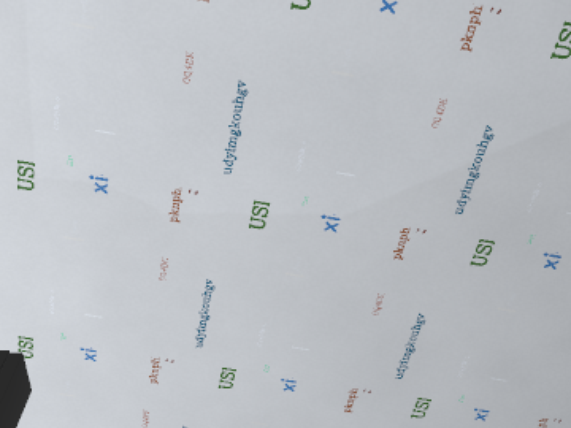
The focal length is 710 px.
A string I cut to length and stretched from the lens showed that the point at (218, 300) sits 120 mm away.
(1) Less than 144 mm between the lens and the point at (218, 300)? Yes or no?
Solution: Yes
